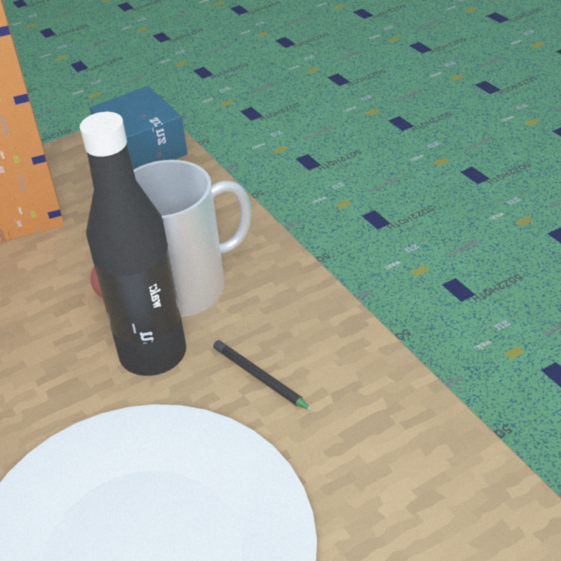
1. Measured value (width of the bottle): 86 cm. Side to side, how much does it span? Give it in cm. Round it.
That 86 cm doesn't fit this picture. I'd estimate 6 cm.
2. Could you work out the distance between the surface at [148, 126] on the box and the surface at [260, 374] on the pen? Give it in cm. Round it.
34 cm
